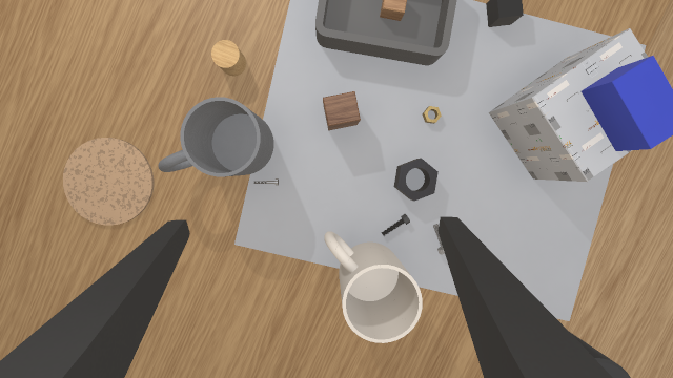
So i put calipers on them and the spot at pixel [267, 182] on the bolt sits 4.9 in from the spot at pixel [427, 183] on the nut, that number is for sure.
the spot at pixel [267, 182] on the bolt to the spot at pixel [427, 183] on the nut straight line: 4.9 in
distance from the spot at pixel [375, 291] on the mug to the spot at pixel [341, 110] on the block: 5.7 in
